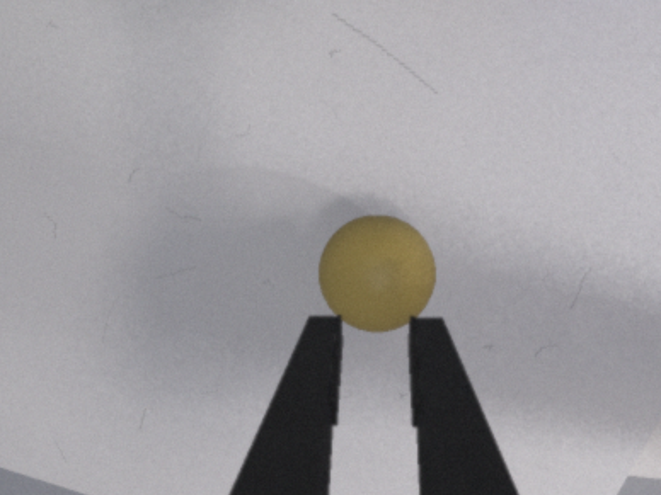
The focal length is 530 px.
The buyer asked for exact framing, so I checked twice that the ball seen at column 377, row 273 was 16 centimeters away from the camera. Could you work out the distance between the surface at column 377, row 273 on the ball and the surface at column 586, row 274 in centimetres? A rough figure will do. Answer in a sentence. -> From the surface at column 377, row 273 on the ball to the surface at column 586, row 274 it is 9 centimeters.
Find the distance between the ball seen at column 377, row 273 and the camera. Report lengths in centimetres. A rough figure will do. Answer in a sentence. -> Along the camera's viewing axis, the ball seen at column 377, row 273 is 16 centimeters out.
